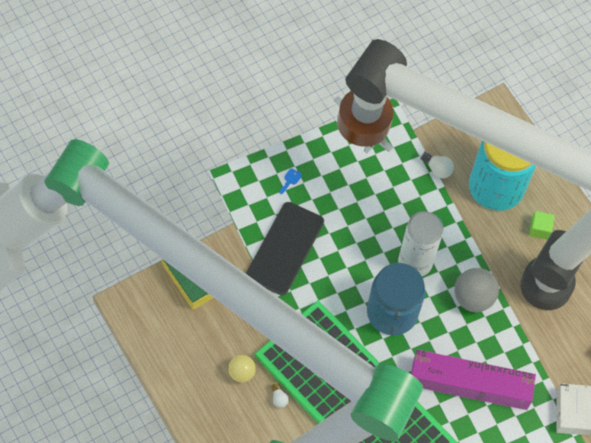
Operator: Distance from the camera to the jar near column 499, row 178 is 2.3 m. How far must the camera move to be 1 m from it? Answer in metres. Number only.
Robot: 1.3
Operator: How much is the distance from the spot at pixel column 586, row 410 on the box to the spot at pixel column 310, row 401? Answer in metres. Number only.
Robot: 0.4
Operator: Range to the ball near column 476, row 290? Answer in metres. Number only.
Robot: 2.28
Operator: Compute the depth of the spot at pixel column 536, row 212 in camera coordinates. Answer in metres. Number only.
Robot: 2.37
